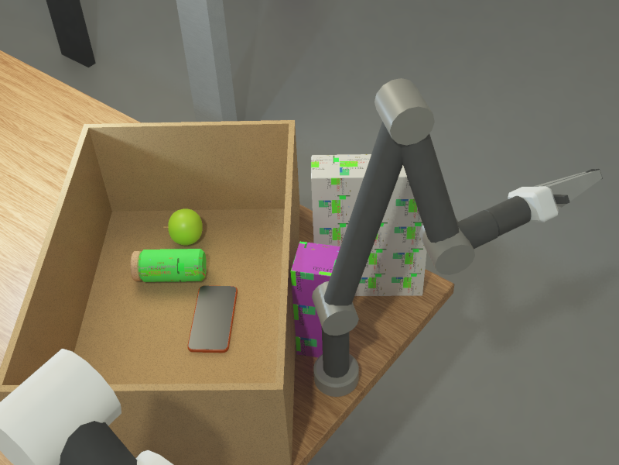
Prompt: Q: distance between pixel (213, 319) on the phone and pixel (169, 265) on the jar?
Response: 134 mm

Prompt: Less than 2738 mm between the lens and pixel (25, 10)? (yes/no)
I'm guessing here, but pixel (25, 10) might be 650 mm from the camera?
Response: No

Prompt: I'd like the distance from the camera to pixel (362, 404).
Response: 2061 mm

